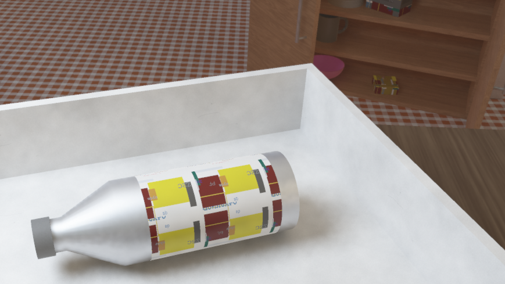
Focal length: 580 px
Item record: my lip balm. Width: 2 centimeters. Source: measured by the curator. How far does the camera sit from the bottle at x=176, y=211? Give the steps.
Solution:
Actual size: about 6.5 cm
Endpoints: (157, 172), (173, 255)
Apparent size = sqrt((173 - 157)^2 + (255 - 172)^2) = 85 px
Depth = focal length * actual size / apparent size = 580 * 6.5 / 85 = 44.4 cm
